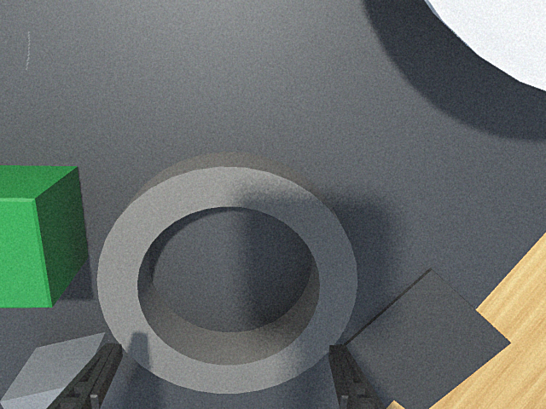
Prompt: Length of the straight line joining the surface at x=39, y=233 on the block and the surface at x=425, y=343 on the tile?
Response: about 18.6 cm

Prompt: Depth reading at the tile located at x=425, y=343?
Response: about 23 cm

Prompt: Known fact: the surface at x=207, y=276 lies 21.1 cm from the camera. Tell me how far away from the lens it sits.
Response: 21.1 cm

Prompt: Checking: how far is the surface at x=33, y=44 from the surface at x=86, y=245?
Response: about 8.5 cm

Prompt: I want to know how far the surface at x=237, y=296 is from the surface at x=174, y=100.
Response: about 9.6 cm

